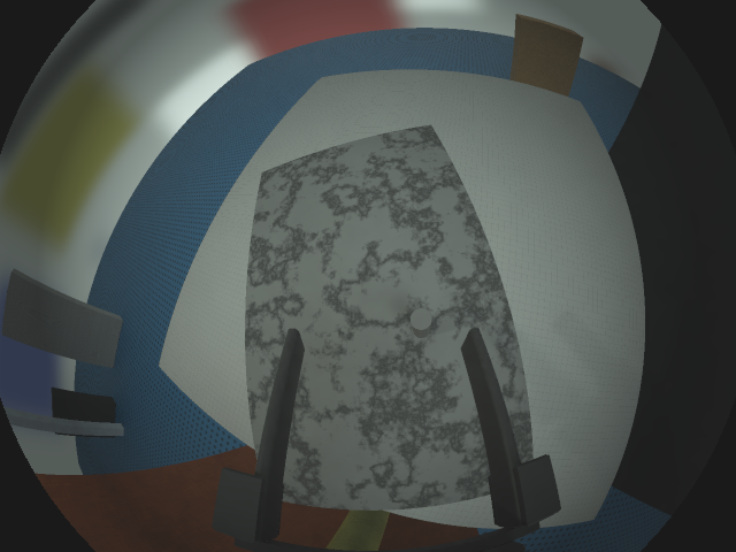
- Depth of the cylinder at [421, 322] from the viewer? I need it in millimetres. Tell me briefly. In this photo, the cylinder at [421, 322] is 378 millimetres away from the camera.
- It's 378 millimetres away.
